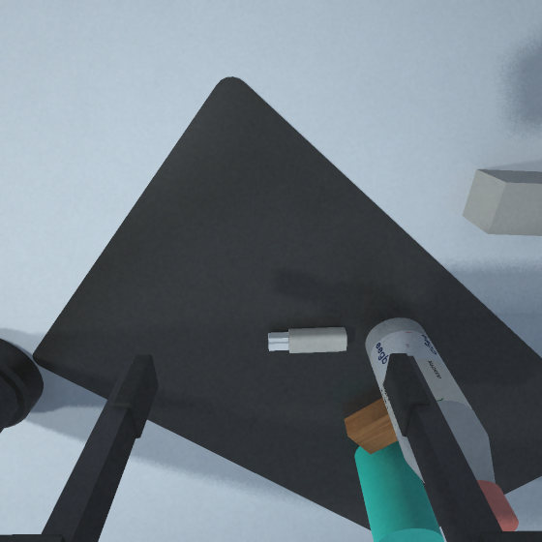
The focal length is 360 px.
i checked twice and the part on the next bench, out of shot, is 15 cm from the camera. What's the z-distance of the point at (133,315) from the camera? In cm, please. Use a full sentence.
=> Relative to the camera, the point at (133,315) sits at a depth of 26.1 cm.
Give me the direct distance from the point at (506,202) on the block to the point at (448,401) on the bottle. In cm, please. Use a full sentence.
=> The direct distance between the point at (506,202) on the block and the point at (448,401) on the bottle works out to 11.2 cm.
